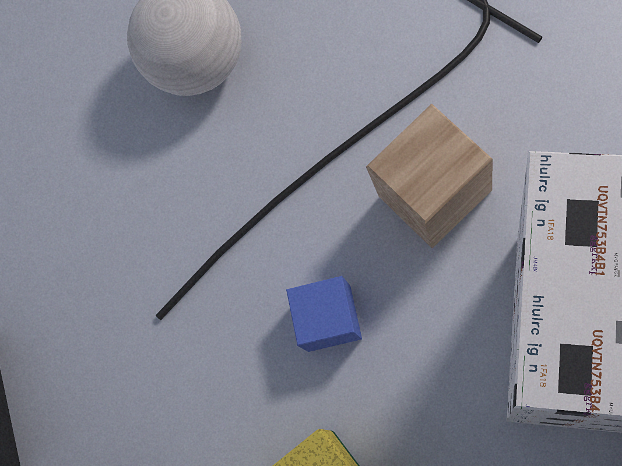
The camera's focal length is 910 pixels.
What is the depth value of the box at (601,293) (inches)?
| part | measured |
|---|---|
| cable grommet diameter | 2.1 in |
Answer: 13.3 in
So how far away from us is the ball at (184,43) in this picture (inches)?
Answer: 19.9 in
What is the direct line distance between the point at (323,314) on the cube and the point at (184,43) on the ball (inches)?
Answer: 6.6 in
